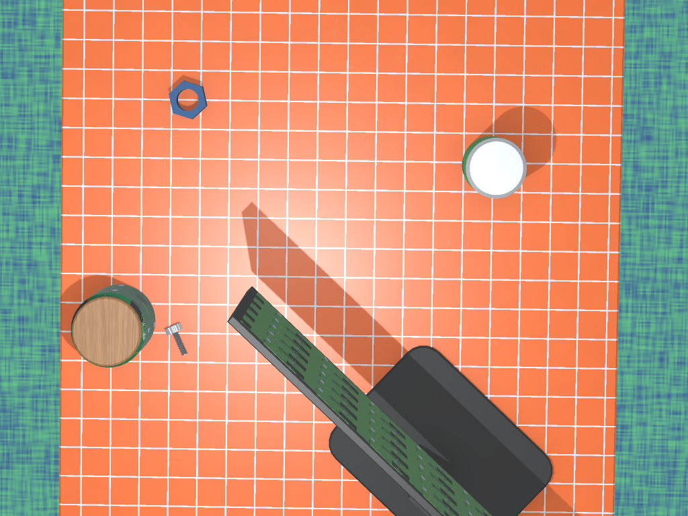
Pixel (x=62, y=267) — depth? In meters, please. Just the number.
2.77

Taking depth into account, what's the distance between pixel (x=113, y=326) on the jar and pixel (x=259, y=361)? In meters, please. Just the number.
0.22

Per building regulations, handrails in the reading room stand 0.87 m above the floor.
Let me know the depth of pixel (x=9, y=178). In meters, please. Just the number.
3.67

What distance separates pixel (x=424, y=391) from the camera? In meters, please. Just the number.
2.77

